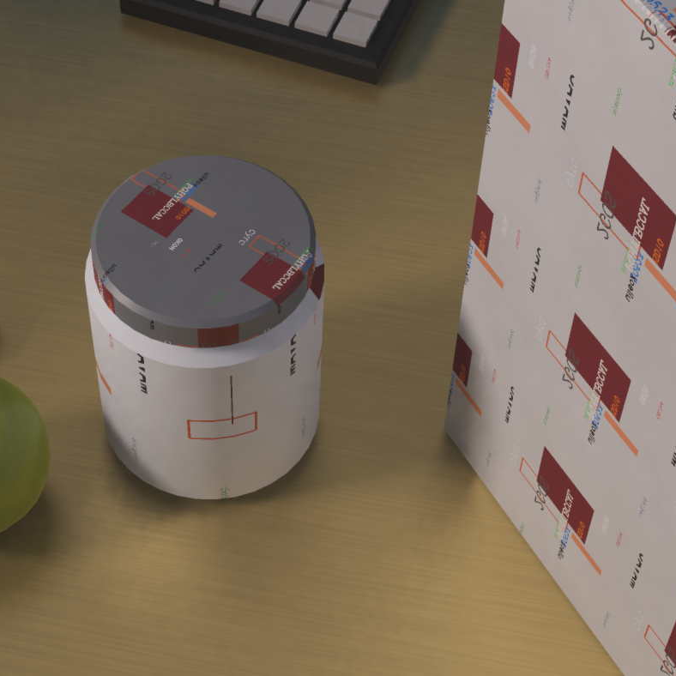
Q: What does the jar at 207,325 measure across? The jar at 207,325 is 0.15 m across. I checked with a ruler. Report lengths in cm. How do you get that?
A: True span ≈ 15.0 cm (as stated)
No estimate is needed, so the answer is 15.0 cm.
